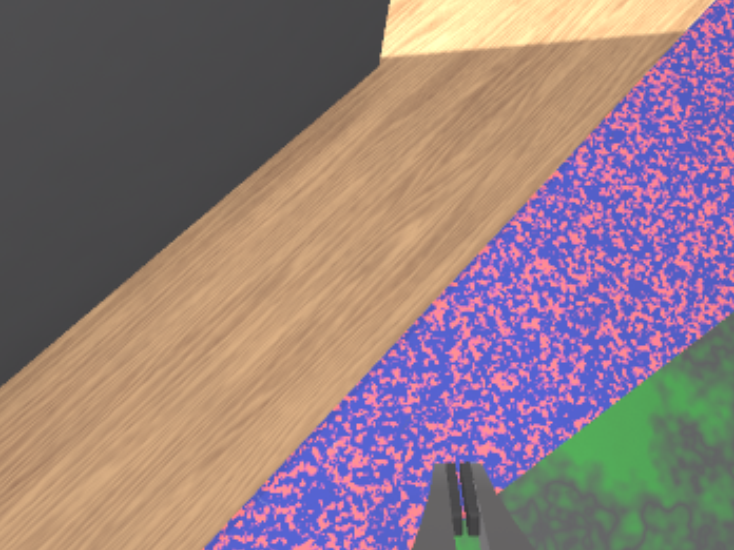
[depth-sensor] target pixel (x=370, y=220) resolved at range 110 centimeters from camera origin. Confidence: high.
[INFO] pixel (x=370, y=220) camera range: 110 centimeters
